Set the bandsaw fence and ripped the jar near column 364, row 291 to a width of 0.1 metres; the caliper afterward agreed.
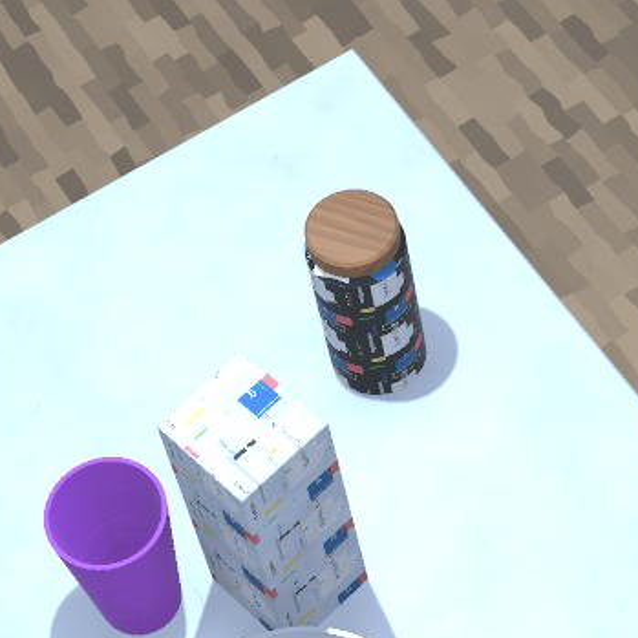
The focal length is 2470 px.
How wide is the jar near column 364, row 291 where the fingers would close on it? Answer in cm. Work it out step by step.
Real size = 10.0 cm (as stated)
No estimate is needed, so the answer is 10.0 cm.
